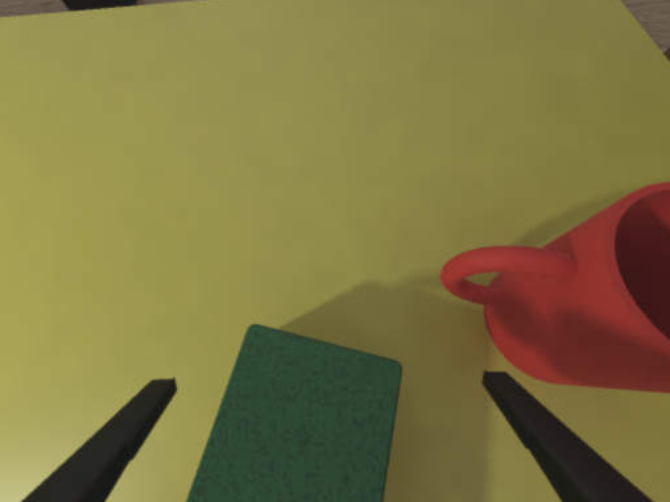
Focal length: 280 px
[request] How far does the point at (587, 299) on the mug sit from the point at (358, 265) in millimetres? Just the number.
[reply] 107
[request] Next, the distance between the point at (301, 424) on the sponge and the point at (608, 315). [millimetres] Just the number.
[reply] 112
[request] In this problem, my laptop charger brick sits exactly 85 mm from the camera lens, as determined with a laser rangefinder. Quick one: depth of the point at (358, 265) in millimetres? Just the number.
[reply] 175
